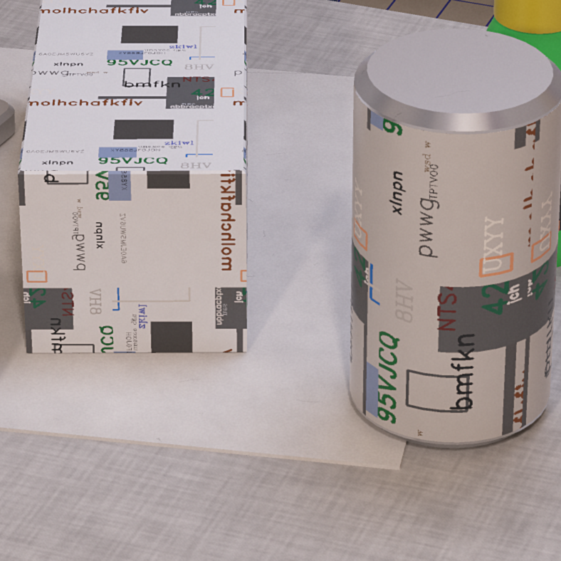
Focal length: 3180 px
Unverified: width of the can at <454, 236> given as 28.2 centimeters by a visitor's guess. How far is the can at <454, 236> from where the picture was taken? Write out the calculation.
Actual size ≈ 6.5 cm
Edges: (351, 234), (557, 242)
Size in the image = √((557 − 351)² + (242 − 234)²) = 206 px
Depth = focal length × actual size / size in the image = 3180 × 6.5 / 206 = 100.3 cm
